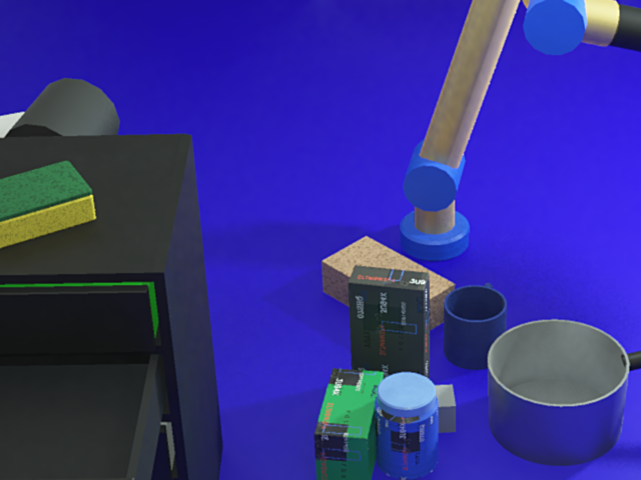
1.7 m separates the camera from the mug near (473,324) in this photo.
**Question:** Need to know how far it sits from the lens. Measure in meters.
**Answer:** 1.7 meters

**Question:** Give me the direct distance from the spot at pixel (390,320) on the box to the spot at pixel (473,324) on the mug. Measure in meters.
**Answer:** 0.11 meters

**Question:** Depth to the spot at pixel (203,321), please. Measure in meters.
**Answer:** 1.5 meters

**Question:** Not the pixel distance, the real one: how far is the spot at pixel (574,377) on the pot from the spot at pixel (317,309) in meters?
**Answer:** 0.32 meters

